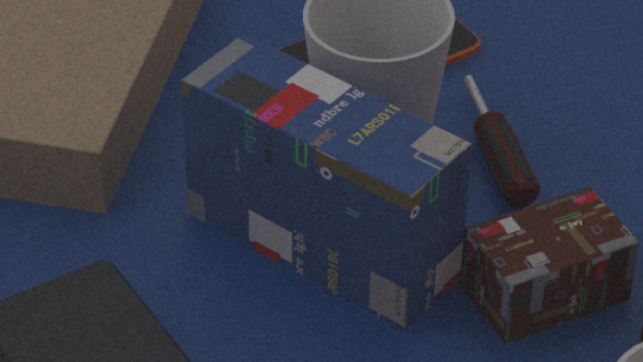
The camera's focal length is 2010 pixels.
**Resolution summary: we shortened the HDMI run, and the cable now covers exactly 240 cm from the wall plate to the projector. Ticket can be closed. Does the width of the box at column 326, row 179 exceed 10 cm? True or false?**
True

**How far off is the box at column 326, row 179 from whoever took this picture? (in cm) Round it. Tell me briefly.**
The distance from the camera to the box at column 326, row 179 is 113 cm.

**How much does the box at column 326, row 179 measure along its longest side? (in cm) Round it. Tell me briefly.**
The overall length of the box at column 326, row 179 works out to 18 cm.

